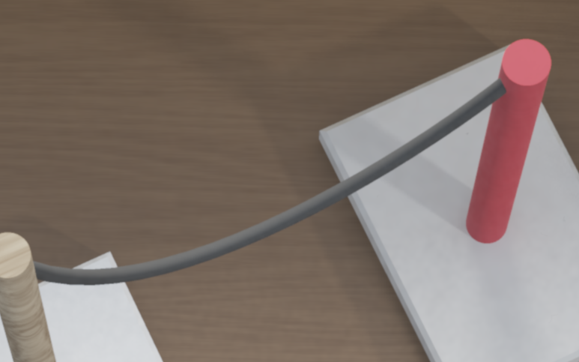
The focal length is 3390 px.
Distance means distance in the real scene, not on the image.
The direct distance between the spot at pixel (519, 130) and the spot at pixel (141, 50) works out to 0.226 m.
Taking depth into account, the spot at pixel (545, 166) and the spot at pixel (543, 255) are 0.036 m apart.
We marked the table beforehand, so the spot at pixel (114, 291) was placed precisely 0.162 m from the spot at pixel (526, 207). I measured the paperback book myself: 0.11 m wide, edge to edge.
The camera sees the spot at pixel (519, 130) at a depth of 1.167 m.
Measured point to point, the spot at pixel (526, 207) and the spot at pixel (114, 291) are 0.162 m apart.
